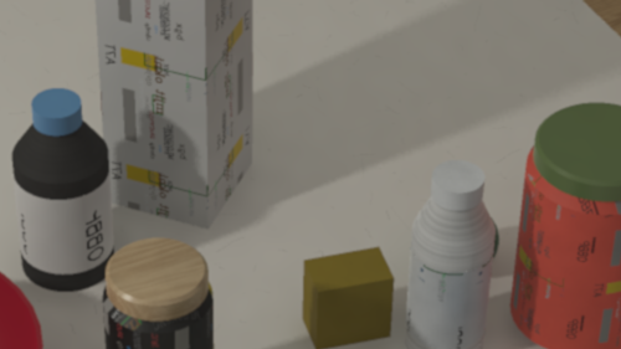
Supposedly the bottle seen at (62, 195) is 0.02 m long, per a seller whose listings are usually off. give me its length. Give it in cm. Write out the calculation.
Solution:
Distance from the camera: about 136.0 cm
Edges: (56, 88), (68, 291)
Size in pixels = sqrt((68 - 56)^2 + (291 - 88)^2) = 203 px
Focal length: about 2220 px
True size = distance from the camera * size in pixels / focal length = 136.0 * 203 / 2220 = 12.4 cm
